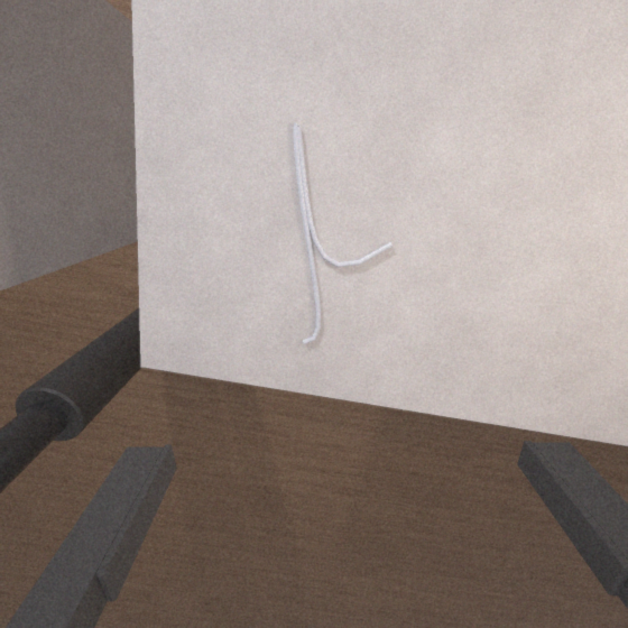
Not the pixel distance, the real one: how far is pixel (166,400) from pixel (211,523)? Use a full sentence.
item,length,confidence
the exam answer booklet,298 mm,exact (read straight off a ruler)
The distance from pixel (166,400) to pixel (211,523) is 715 mm.
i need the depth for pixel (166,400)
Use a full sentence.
In camera coordinates, pixel (166,400) has a depth of 1330 mm.
